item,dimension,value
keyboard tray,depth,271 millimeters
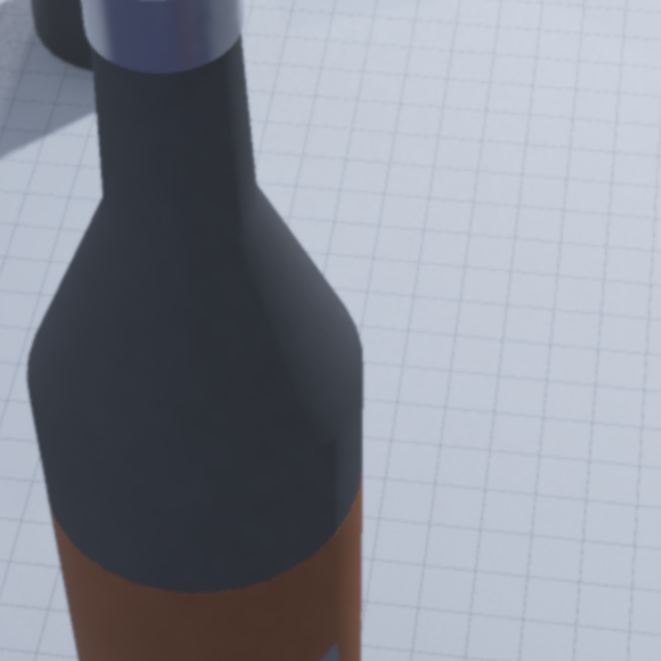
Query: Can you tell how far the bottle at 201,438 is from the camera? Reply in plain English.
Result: Depth: 435 millimeters.
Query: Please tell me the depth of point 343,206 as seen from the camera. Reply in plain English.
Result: It's 763 millimeters away.
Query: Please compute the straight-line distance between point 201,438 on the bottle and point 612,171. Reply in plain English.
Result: I get 372 millimeters.
